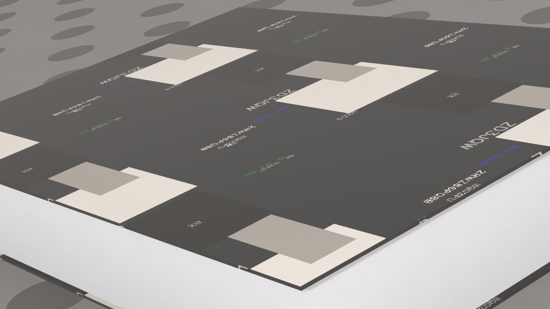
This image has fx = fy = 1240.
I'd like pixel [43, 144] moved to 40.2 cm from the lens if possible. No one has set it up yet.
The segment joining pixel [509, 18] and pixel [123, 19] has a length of 25.2 cm.
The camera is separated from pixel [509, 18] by 51.4 cm.
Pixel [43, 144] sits 38.6 cm from the camera.
